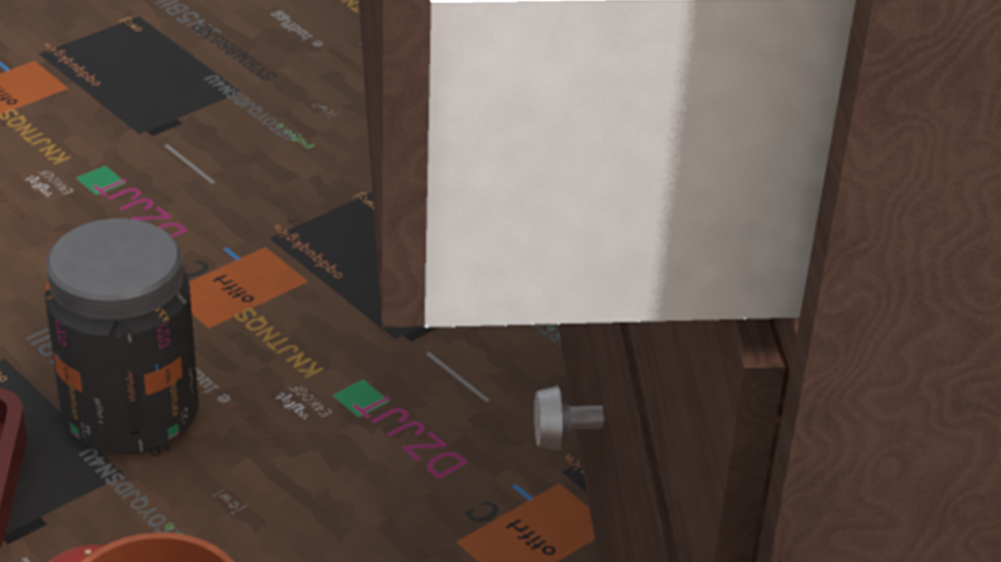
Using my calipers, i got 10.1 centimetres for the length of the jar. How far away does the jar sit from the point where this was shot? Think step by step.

Actual size = 10.1 cm (from the question)
Opposite edges: (110, 219), (133, 452)
Size in pixels = √((133 - 110)² + (452 - 219)²) = 234 px
Focal length ≈ 2070 px
Depth = focal length × actual size / size in pixels = 2070 × 10.1 / 234 = 89.3 cm
